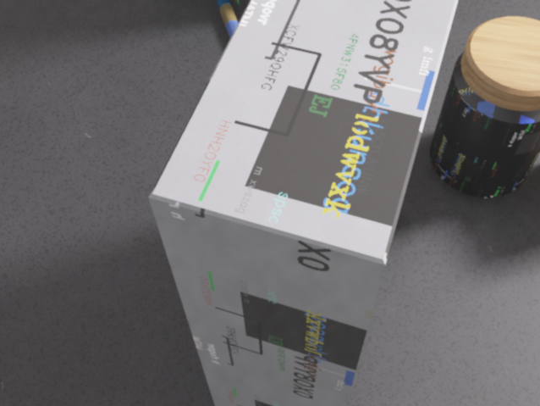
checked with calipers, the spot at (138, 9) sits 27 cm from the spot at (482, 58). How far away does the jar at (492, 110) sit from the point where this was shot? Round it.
34 cm

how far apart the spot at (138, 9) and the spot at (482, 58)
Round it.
27 cm

